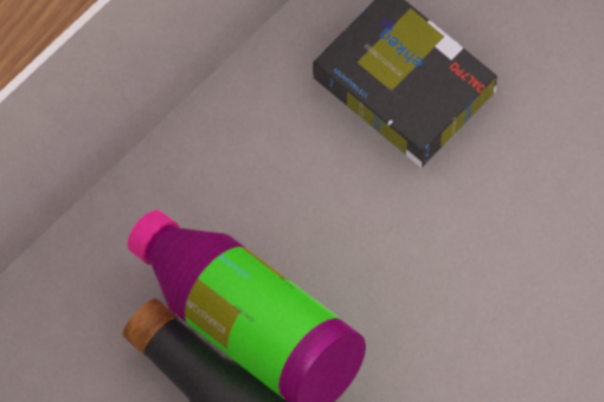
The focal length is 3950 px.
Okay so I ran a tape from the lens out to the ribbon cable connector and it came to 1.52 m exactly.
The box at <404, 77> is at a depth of 2.36 m.
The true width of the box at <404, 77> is 0.09 m.
